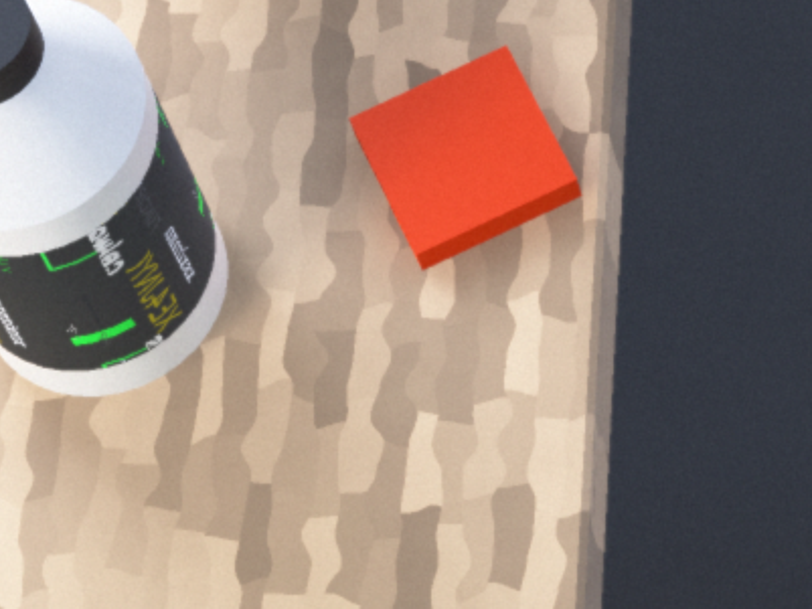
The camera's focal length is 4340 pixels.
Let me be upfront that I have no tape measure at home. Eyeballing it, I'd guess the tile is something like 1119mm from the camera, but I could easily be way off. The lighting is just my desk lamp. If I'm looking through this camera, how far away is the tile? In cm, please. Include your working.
Actual size ≈ 4.6 cm
Endpoints: (385, 194), (545, 119)
Size in pixels = √((545 - 385)² + (194 - 119)²) = 177 px
Depth = focal length × actual size / size in pixels = 4340 × 4.6 / 177 = 112.8 cm
